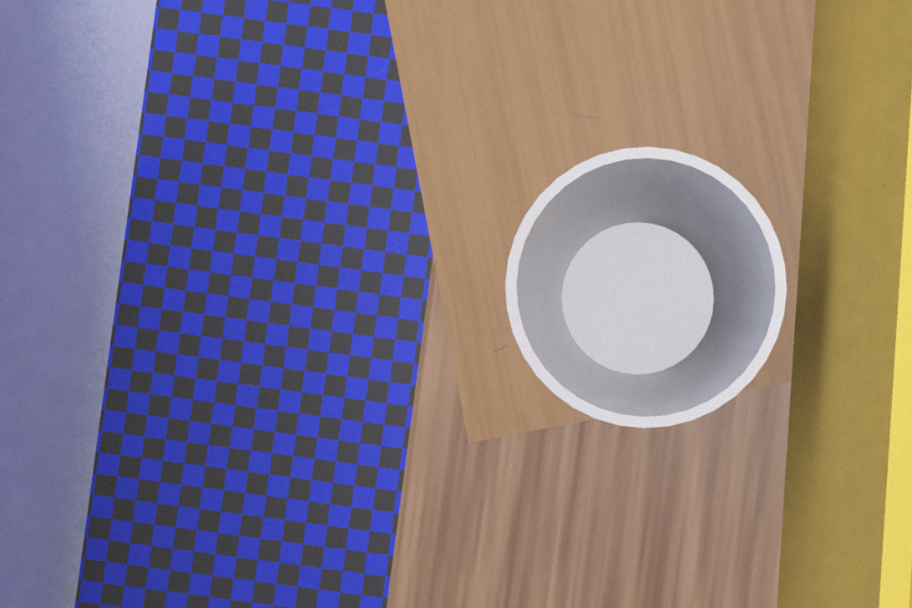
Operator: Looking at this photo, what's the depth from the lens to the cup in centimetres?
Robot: 66.6 cm
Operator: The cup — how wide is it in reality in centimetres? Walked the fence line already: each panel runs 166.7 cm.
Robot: 7.7 cm
